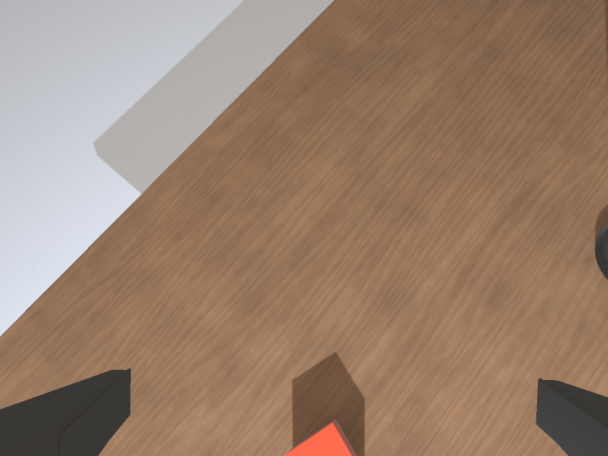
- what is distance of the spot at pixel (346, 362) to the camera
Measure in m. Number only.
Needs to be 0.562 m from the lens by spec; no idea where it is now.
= 0.436
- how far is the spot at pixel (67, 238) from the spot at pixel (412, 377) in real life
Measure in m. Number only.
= 1.413
